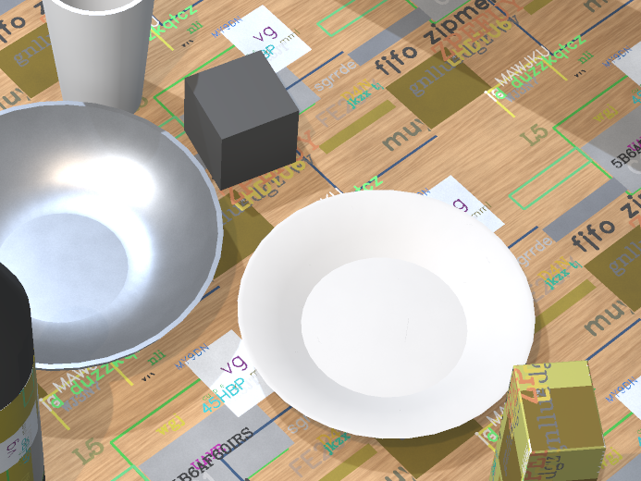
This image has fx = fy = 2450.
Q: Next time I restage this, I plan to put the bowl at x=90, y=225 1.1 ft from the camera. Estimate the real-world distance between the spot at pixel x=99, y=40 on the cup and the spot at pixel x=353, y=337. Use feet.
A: 0.7
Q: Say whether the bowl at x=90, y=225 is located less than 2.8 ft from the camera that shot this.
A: No.
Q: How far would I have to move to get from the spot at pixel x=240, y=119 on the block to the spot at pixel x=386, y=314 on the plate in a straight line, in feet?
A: 0.5
